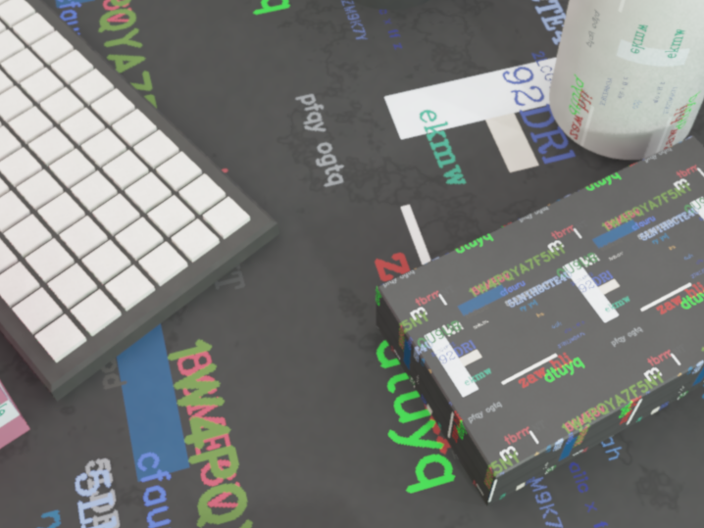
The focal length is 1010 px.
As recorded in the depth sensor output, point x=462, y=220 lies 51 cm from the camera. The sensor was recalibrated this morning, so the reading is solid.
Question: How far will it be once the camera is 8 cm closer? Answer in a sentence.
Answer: That would be 43 cm.

